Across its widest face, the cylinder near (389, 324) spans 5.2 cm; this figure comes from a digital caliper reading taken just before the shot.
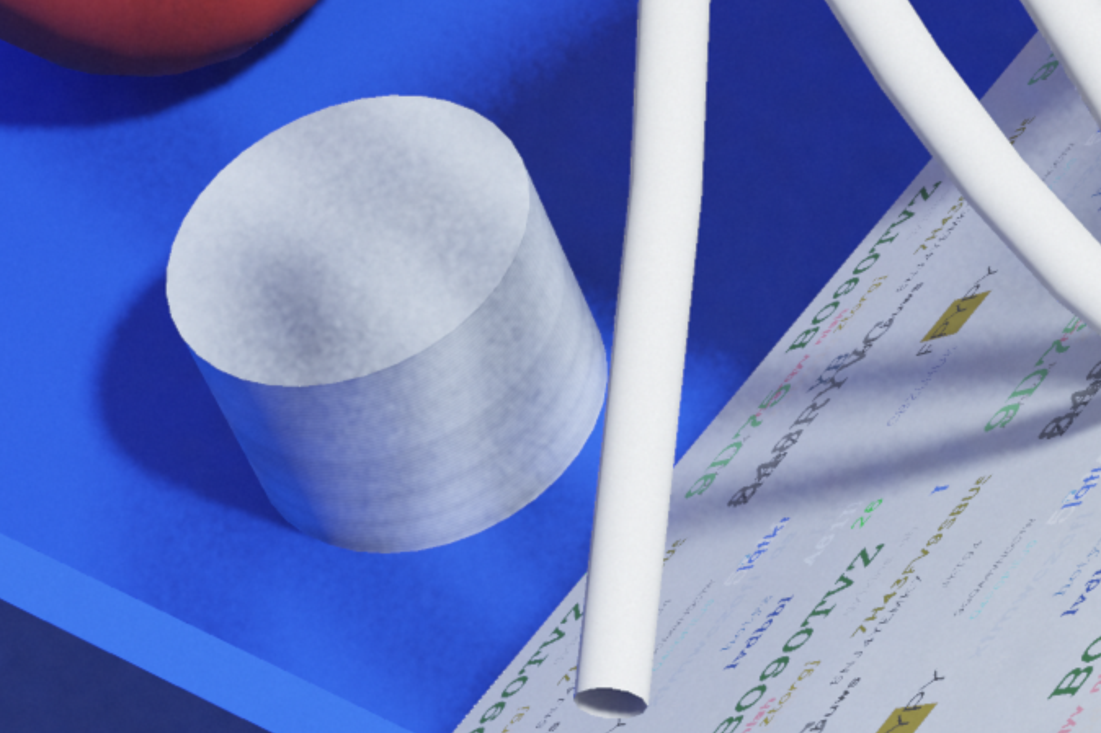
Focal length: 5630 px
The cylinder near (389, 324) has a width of 5.2 cm.
